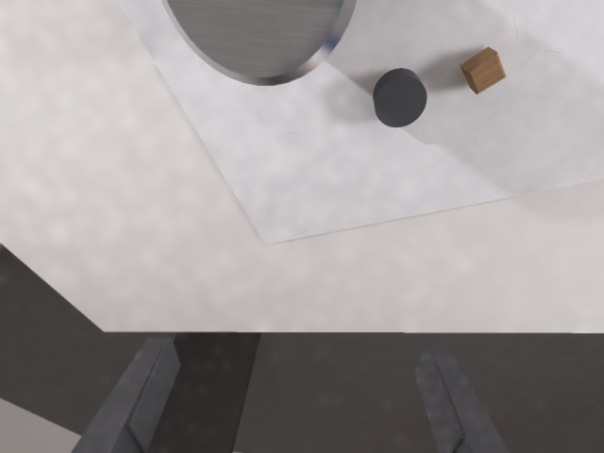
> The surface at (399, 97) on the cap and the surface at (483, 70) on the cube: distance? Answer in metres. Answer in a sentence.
It's about 0.051 m.
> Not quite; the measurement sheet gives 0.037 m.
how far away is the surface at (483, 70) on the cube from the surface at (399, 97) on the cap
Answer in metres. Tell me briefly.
Straight line: 0.037 m.
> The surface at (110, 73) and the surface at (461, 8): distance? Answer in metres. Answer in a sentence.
I get 0.184 m.
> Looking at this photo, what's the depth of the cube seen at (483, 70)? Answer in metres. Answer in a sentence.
The camera is 0.135 m from the cube seen at (483, 70).
